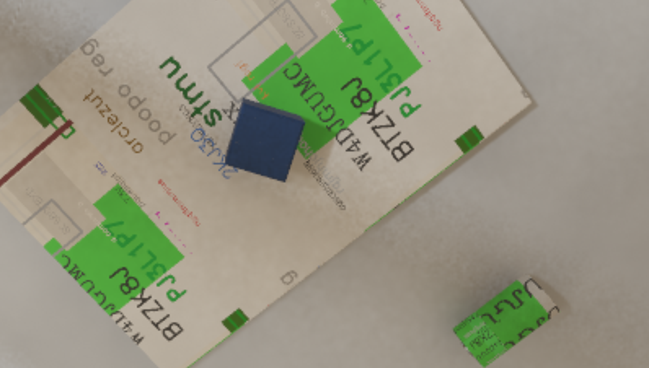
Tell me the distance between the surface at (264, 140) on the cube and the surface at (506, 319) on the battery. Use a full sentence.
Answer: The distance from the surface at (264, 140) on the cube to the surface at (506, 319) on the battery is 16cm.
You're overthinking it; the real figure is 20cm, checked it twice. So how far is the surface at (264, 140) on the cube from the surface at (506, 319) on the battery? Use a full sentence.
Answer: The straight-line distance between the surface at (264, 140) on the cube and the surface at (506, 319) on the battery is 20cm.
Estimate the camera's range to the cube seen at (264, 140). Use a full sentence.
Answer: The range from the camera to the cube seen at (264, 140) is 38cm.
